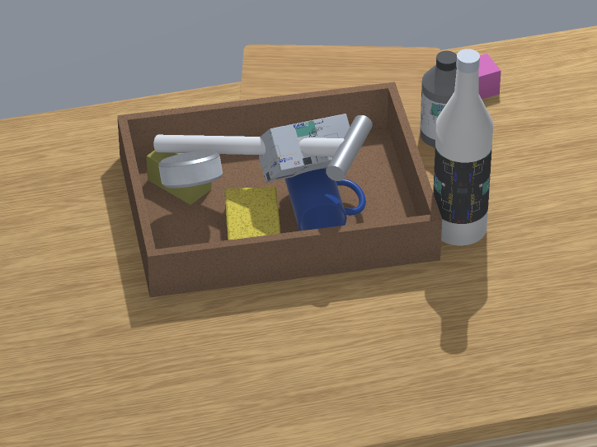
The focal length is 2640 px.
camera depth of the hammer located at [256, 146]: 11.9 ft
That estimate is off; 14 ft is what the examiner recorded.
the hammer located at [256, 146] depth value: 14 ft
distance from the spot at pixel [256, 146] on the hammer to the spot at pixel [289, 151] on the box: 0.2 ft
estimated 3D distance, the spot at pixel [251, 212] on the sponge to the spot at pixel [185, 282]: 0.6 ft
